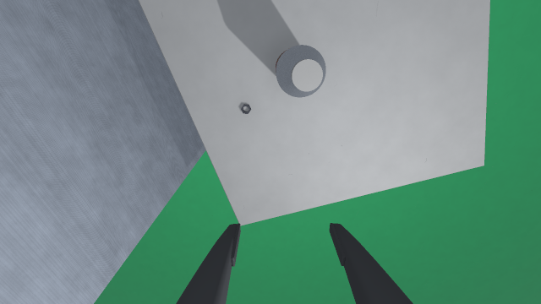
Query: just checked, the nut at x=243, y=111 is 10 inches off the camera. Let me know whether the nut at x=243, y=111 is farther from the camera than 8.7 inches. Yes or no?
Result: Yes.
